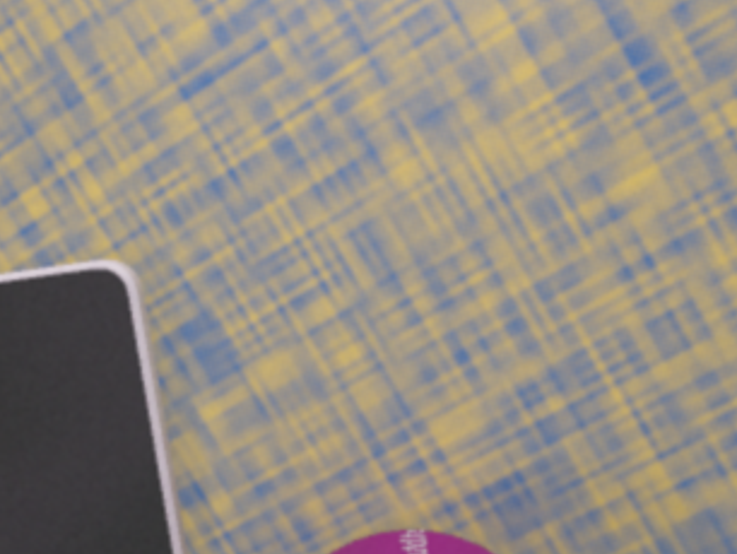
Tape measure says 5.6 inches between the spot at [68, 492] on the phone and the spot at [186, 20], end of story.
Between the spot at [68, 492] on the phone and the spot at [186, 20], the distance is 5.6 inches.
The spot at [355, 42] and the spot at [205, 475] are 5.2 inches apart.
